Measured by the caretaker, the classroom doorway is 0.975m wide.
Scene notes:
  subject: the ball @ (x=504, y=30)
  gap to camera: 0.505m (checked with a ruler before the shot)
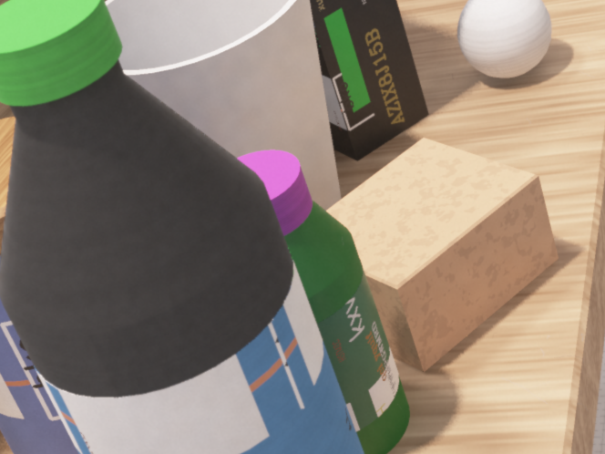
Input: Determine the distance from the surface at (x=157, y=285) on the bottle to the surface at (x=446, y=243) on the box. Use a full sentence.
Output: The straight-line distance between the surface at (x=157, y=285) on the bottle and the surface at (x=446, y=243) on the box is 0.153m.
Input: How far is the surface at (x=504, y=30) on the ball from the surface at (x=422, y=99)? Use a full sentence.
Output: From the surface at (x=504, y=30) on the ball to the surface at (x=422, y=99) it is 0.038m.
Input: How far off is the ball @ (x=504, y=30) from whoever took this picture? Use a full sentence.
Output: The ball @ (x=504, y=30) sits 0.505m from the camera.
